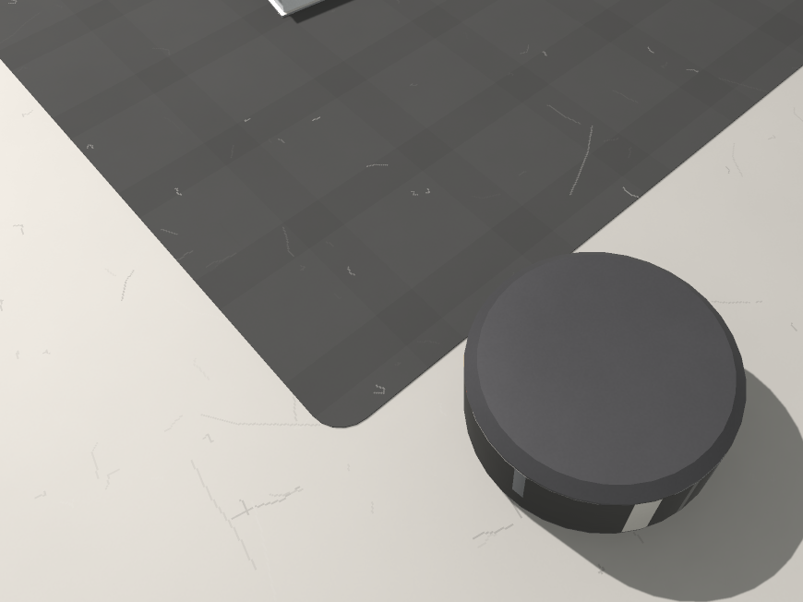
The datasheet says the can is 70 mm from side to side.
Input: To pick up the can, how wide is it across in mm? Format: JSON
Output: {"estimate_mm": 70}
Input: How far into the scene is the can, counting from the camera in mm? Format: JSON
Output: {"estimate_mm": 204}
